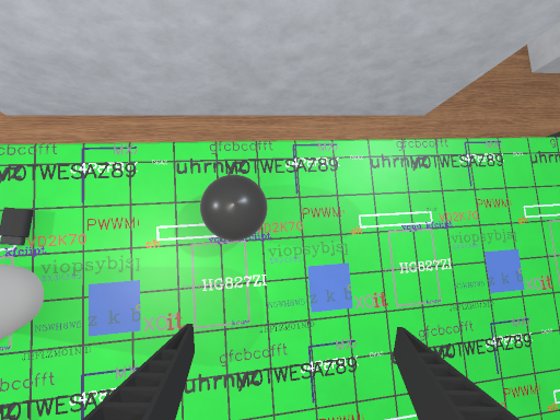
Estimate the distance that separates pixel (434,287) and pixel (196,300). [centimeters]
27.6cm
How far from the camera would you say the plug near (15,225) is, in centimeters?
31.1cm
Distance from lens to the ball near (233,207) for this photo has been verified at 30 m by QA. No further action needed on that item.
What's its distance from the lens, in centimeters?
30 m can't be right. It looks like about 29.5cm.
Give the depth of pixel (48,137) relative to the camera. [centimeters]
104.4cm
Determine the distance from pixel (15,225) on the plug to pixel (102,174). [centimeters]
9cm
